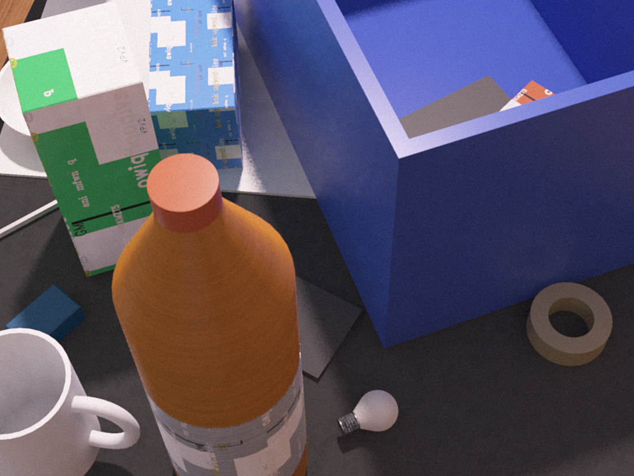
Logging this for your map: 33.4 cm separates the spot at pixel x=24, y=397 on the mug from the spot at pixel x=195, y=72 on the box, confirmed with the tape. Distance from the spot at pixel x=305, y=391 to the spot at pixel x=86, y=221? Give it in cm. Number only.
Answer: 24
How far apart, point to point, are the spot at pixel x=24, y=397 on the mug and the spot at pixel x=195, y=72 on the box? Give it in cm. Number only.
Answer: 33.4
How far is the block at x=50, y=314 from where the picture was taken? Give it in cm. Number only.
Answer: 91.6
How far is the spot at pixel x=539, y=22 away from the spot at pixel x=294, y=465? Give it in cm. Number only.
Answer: 58.2
